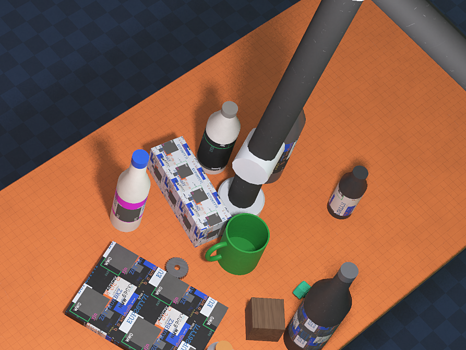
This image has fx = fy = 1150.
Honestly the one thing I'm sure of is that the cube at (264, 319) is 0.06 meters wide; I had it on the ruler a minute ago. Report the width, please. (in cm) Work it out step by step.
Physical size ≈ 6.0 cm (from the question)
No estimate is needed, so the answer is 6.0 cm.
